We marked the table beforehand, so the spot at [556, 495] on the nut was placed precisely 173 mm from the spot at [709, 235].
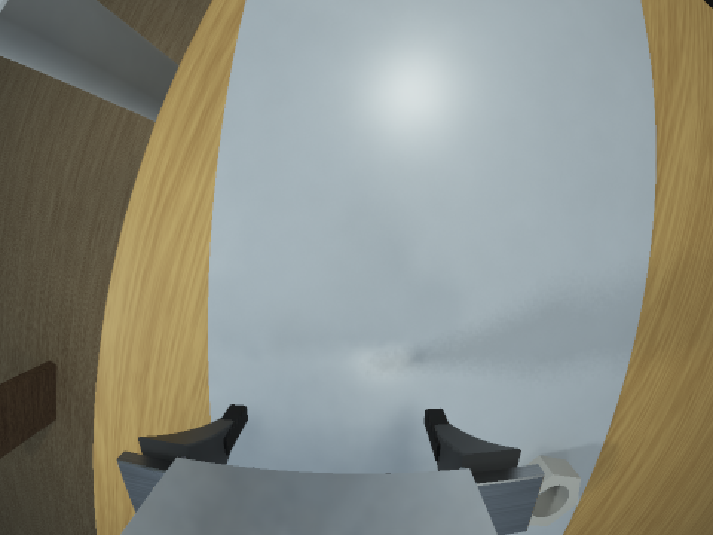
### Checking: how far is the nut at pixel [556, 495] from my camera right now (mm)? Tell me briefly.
Depth: 159 mm.

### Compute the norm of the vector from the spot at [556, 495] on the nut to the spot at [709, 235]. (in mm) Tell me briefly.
173 mm

